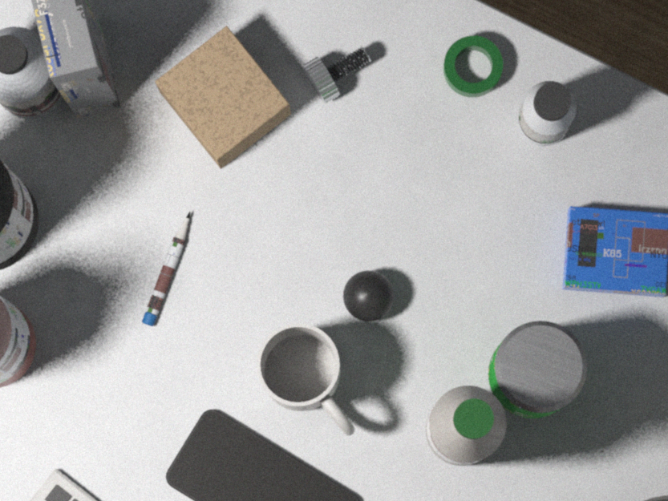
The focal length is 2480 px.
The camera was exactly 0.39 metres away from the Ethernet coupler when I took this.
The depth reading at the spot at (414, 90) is 2.12 metres.
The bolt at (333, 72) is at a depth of 2.1 metres.
